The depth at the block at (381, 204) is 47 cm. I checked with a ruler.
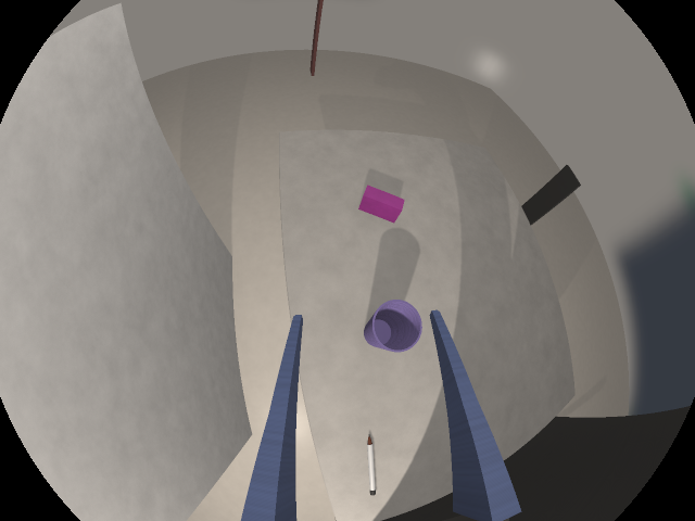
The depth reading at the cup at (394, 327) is 40 cm.
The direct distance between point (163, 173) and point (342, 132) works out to 55 cm.
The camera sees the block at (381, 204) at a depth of 47 cm.
